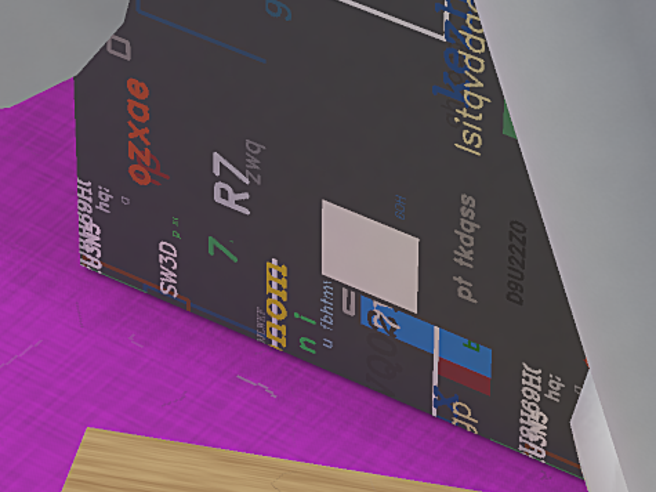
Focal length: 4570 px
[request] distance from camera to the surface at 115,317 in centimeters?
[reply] 111.8 cm
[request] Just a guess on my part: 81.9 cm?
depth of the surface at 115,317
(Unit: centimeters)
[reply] 111.8 cm
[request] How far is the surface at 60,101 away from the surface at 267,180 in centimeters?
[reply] 12.3 cm
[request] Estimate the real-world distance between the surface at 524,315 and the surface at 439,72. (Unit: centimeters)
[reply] 6.5 cm
